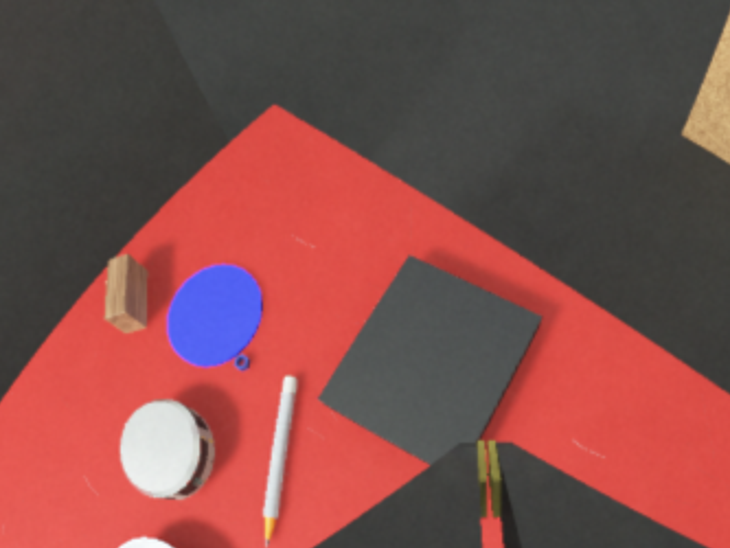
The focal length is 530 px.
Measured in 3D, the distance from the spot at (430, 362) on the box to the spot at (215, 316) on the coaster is 213 mm.
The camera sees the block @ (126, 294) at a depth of 484 mm.
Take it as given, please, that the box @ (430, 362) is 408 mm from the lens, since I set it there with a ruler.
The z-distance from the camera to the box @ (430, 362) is 408 mm.
